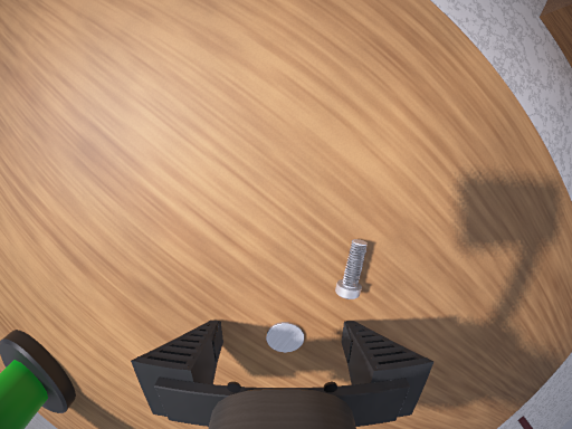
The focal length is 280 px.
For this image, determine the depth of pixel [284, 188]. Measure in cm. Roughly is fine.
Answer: 13
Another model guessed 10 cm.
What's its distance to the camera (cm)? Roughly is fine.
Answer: 13
